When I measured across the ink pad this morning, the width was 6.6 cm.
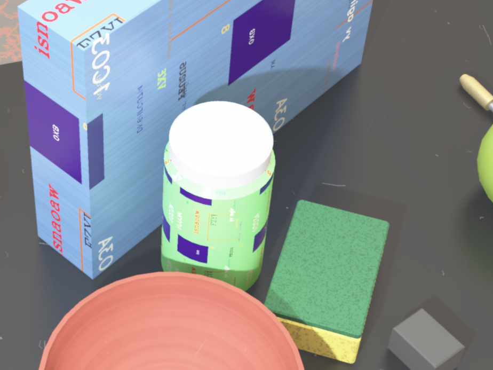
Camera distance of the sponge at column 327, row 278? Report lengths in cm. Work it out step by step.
Actual size ≈ 6.2 cm
Endpoints: (275, 268), (372, 293)
Size in pixels = √((372 − 275)² + (293 − 268)²) = 100 px
Focal length ≈ 1170 px
Distance = focal length × actual size ÷ size in pixels = 1170 × 6.2 ÷ 100 = 72.5 cm
